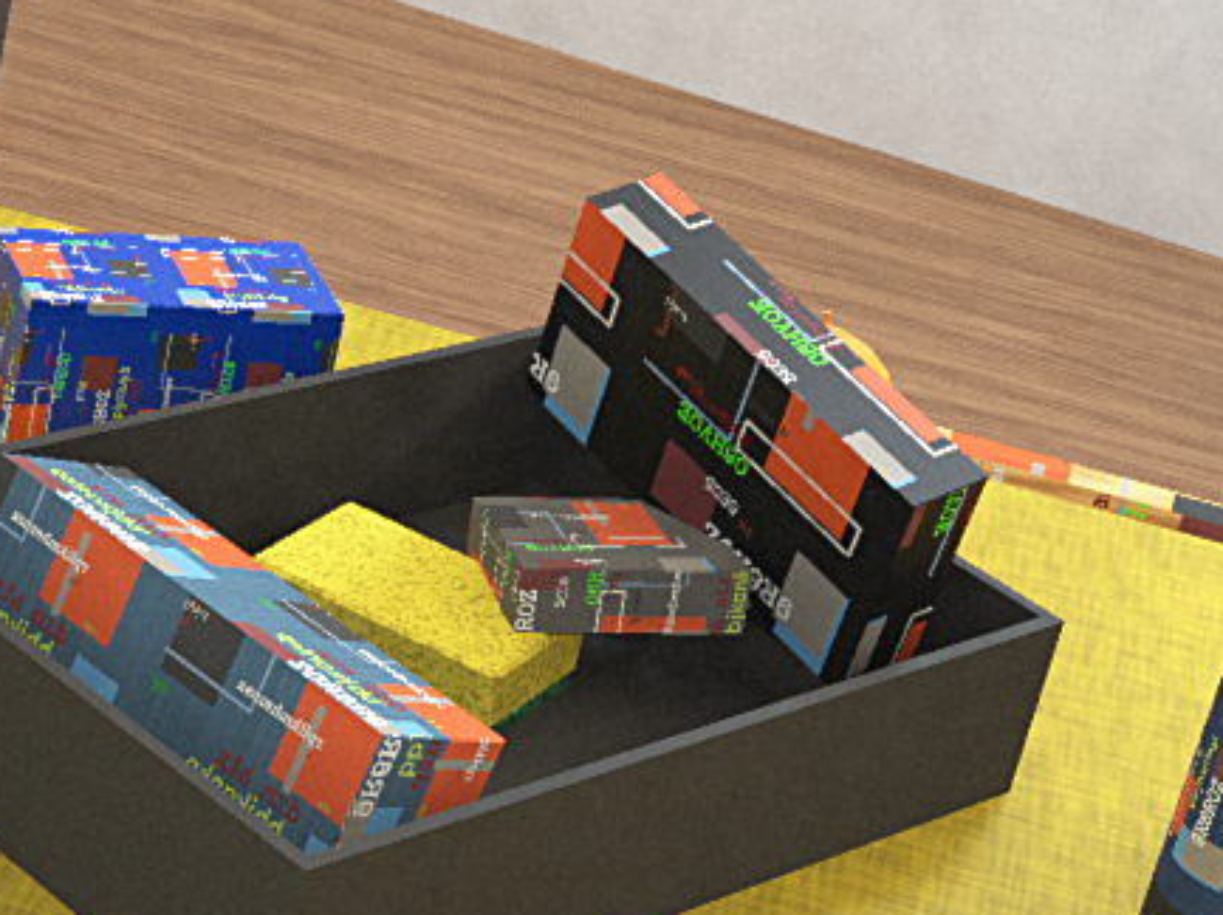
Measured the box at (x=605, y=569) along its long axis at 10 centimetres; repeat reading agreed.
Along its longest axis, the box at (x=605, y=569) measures 10 centimetres.
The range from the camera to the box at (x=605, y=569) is 148 centimetres.
